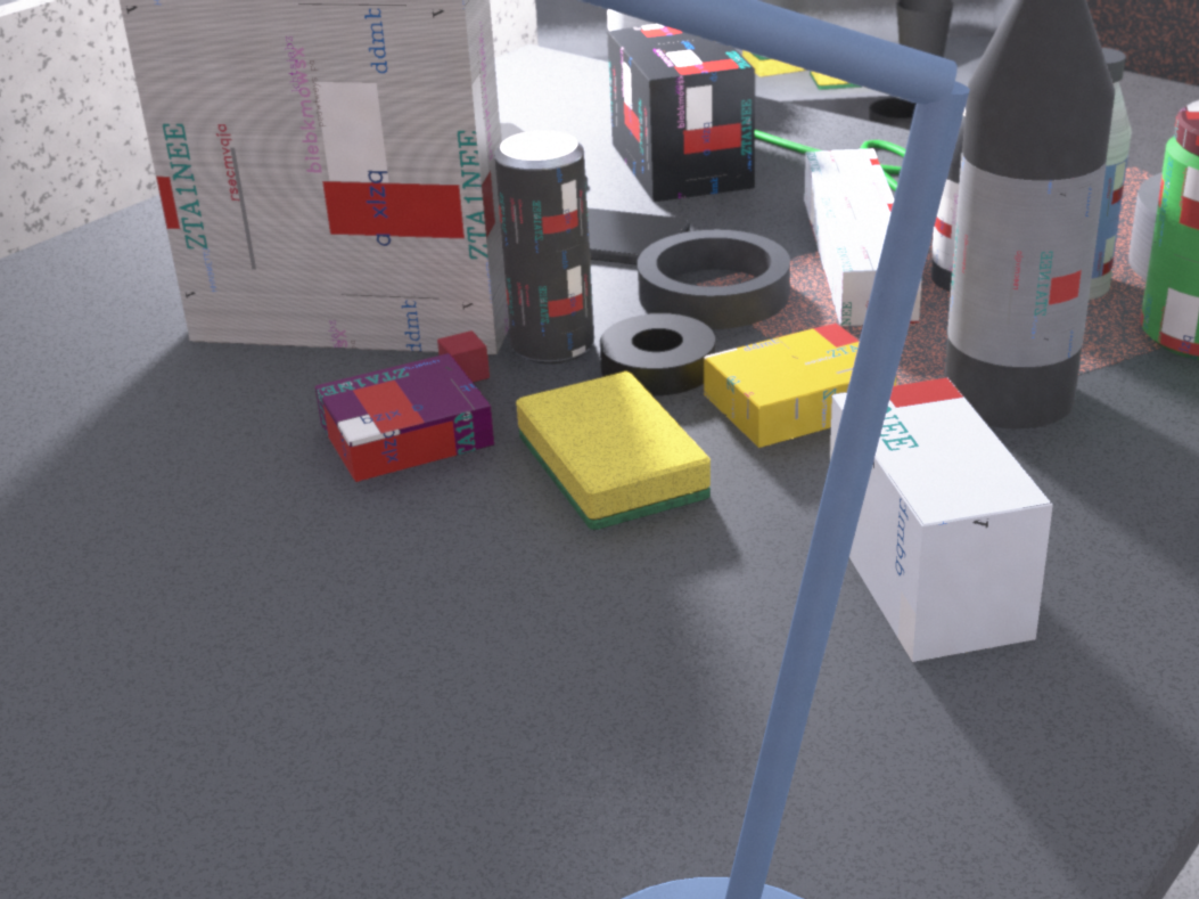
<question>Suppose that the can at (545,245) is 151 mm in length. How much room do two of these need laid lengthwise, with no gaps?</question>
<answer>302 mm.</answer>
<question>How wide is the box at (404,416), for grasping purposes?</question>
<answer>About 96 mm.</answer>
